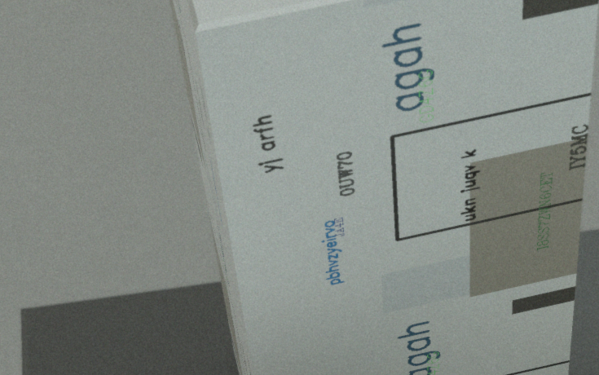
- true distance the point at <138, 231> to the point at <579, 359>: 126 centimetres
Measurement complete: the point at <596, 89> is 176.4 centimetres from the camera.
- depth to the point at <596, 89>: 176.4 centimetres
